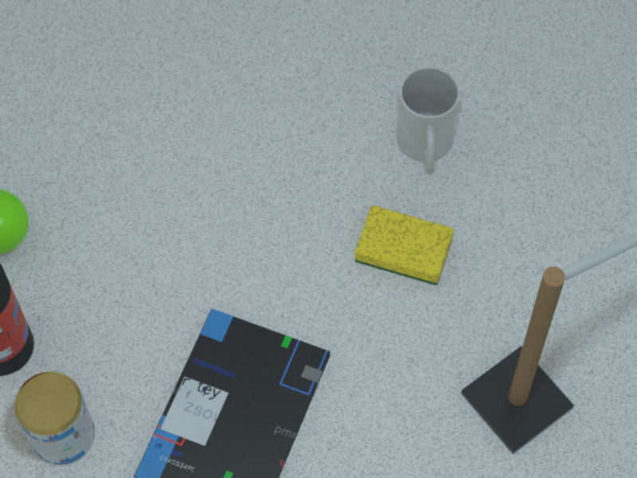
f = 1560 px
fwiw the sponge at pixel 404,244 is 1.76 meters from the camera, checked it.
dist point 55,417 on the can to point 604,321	0.62 meters
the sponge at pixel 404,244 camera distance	1.76 meters
